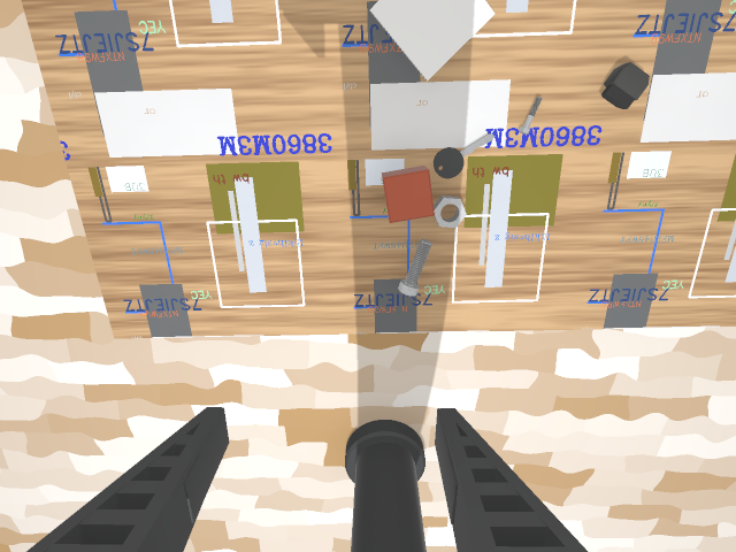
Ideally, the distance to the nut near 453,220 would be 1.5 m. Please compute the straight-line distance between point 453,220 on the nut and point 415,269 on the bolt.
0.056 m
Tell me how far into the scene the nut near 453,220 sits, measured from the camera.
0.363 m
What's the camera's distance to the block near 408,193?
0.328 m
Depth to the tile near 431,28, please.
0.317 m
